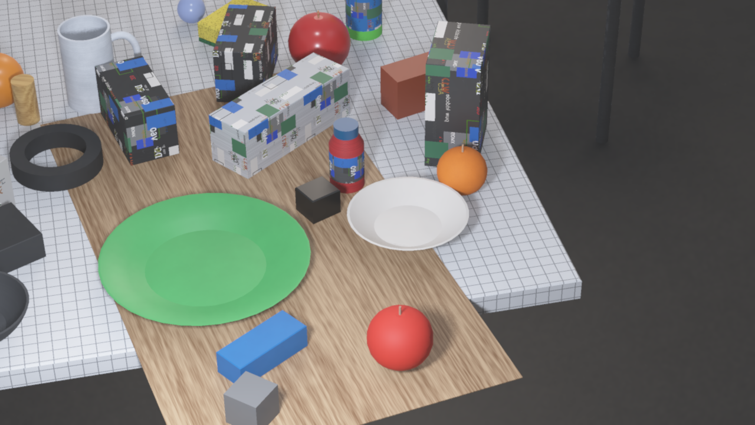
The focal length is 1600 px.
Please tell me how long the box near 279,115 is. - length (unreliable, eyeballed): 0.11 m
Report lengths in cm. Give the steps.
Depth ~ 201.6 cm
Endpoints: (212, 156), (349, 75)
Apparent size = sqrt((349 - 212)**2 + (156 - 75)**2) = 159 px
Real size = depth * apparent size / focal length = 201.6 * 159 / 1600 = 20.0 cm
